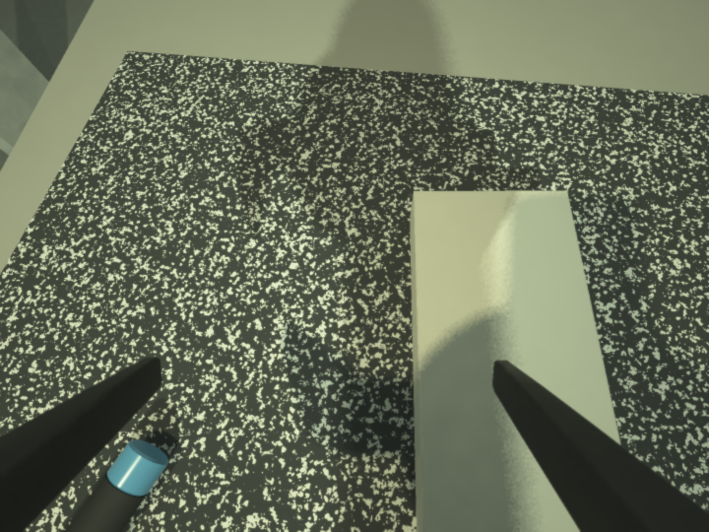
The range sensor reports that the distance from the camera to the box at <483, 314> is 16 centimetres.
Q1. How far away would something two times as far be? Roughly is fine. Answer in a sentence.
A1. Going by the figure you gave, it's 32 centimetres.

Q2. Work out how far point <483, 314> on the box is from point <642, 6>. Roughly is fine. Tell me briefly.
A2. Straight line: 27 centimetres.

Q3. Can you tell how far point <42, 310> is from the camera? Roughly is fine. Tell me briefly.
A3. 20 centimetres from the camera.

